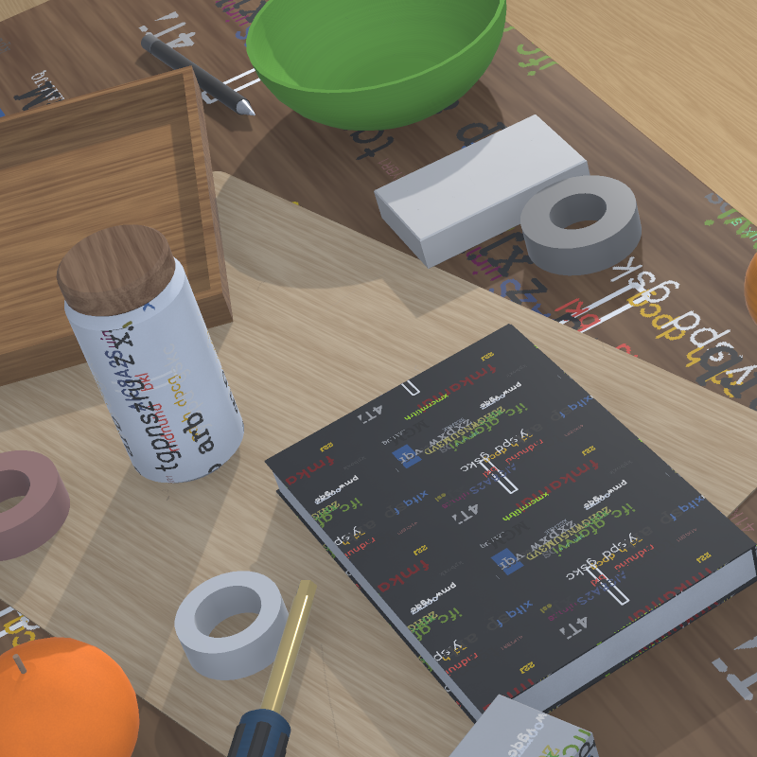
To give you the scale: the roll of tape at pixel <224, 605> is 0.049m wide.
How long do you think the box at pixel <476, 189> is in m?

0.11m

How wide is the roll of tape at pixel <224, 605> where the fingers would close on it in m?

0.049m

